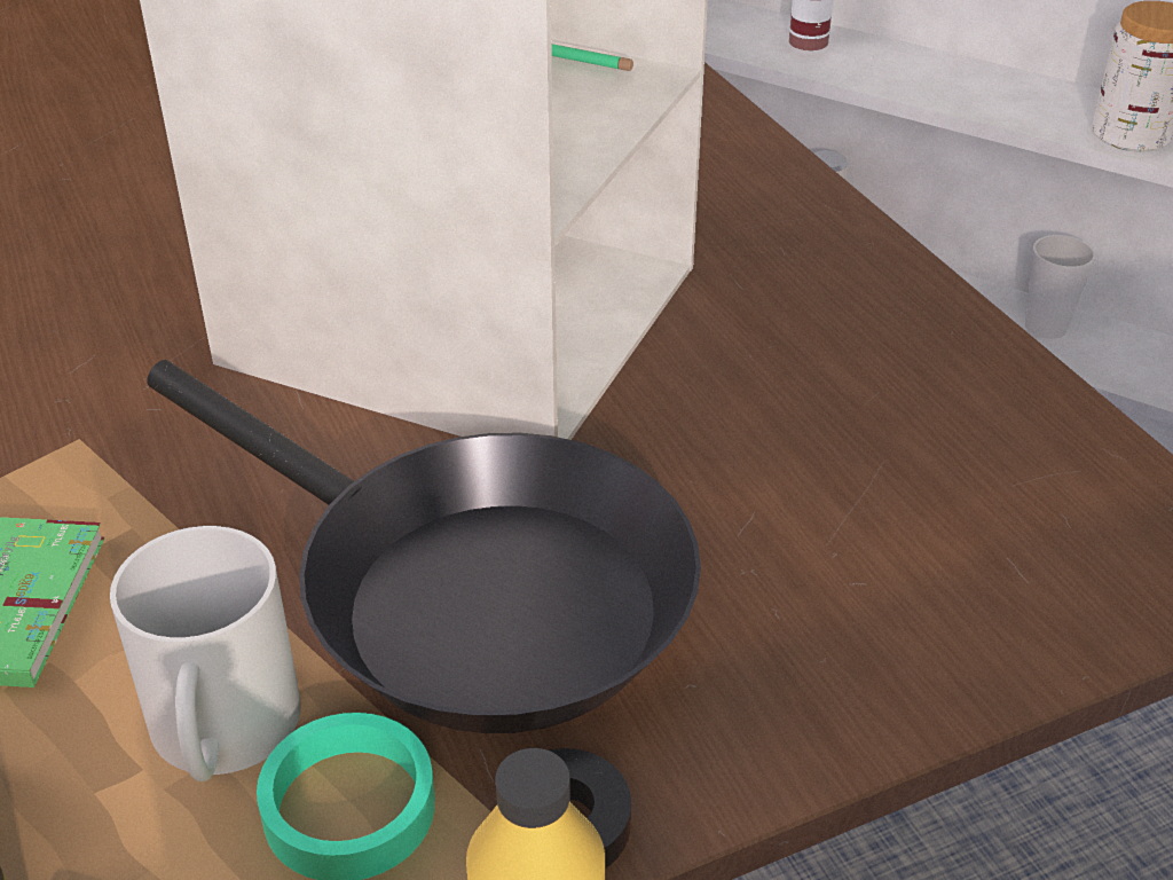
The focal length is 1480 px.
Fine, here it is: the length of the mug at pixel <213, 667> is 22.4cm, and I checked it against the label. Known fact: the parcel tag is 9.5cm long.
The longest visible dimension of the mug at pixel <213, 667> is 22.4cm.
